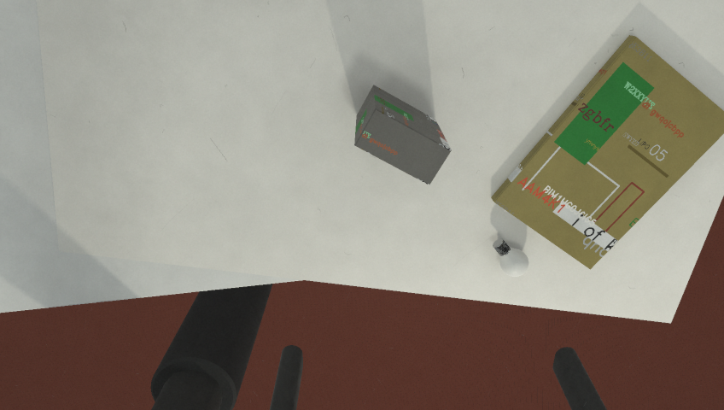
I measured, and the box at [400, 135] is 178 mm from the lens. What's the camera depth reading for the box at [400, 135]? 178 mm
